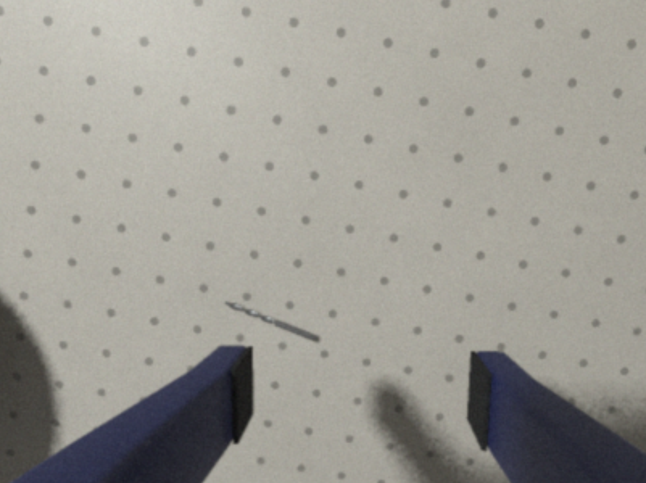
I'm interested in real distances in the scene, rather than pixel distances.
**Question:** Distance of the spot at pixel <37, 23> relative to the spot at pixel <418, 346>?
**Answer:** That's roughly 24.6cm.

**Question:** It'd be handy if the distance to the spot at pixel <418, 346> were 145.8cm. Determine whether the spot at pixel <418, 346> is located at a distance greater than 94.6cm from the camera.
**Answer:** No

